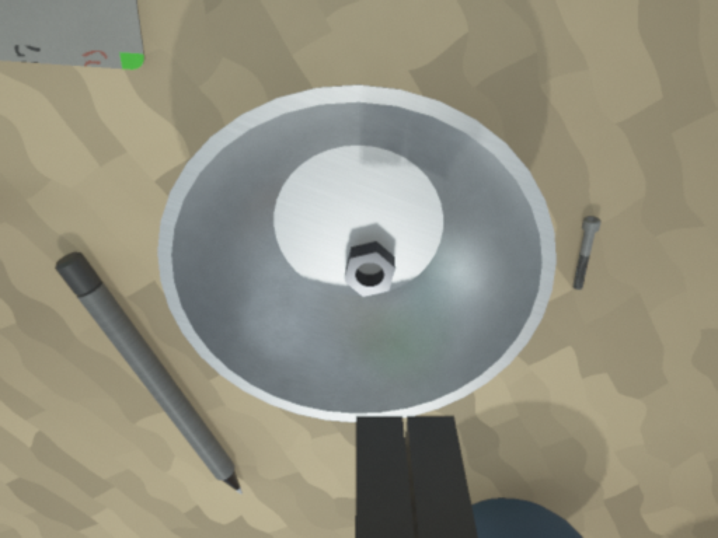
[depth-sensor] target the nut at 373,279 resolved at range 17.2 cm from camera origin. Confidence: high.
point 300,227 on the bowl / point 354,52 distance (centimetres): 5.3
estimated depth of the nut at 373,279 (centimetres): 17.2
